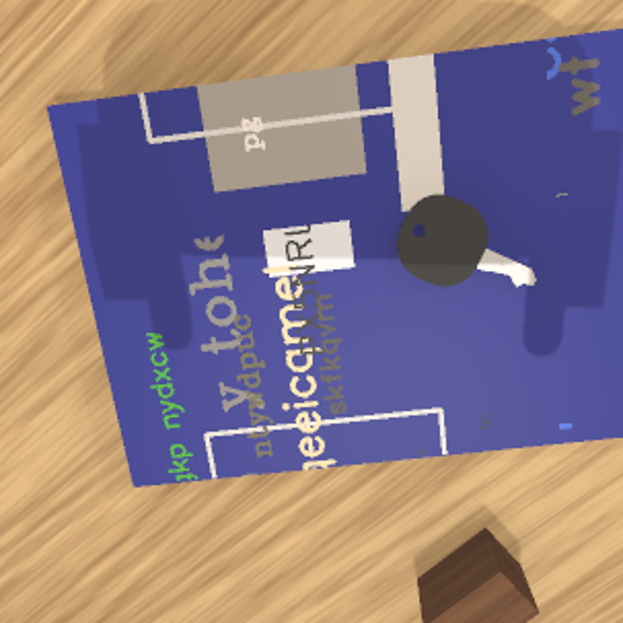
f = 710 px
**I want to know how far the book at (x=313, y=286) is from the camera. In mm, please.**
233

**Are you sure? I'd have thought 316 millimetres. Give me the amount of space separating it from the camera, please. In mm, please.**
233

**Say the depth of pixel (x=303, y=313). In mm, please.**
235

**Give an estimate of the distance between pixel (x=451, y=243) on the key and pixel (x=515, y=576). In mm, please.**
117

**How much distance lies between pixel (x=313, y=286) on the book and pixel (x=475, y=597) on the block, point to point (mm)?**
117

